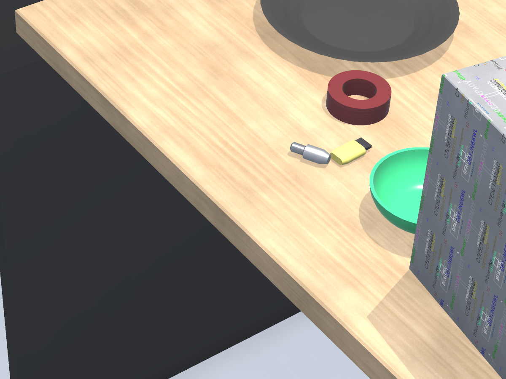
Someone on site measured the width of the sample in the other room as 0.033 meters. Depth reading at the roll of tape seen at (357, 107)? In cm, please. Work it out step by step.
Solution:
Actual size ~ 5.7 cm
Edge pixels: (326, 94), (390, 101)
Size in pixels = sqrt((390 - 326)**2 + (101 - 94)**2) = 64 px
Focal length ~ 1430 px
Distance from the camera = focal length * actual size / size in pixels = 1430 * 5.7 / 64 = 127.4 cm
